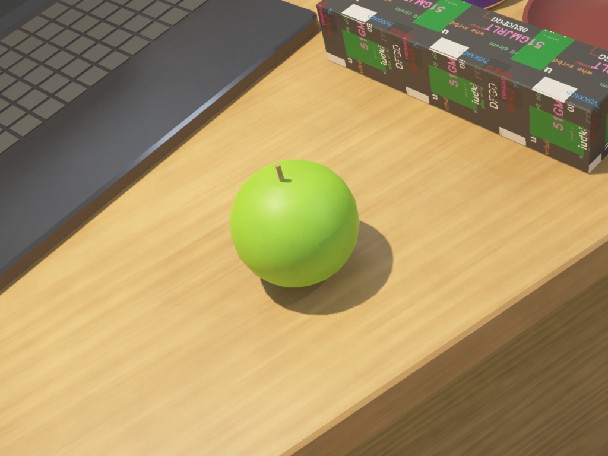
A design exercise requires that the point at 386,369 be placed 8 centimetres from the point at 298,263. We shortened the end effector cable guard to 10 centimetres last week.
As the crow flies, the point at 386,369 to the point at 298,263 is 6 centimetres.
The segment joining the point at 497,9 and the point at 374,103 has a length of 11 centimetres.
